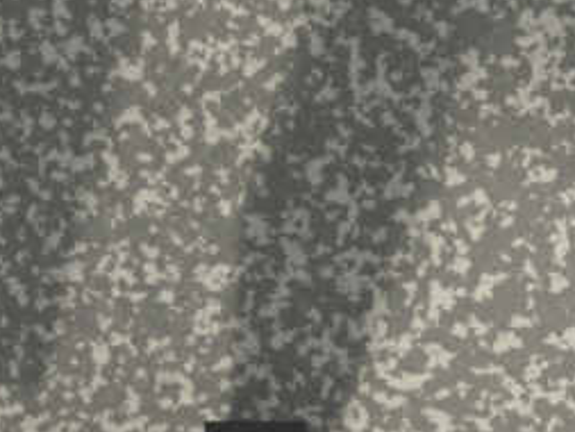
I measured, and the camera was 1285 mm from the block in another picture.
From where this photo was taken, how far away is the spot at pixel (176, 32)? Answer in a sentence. The spot at pixel (176, 32) is at a depth of 121 mm.
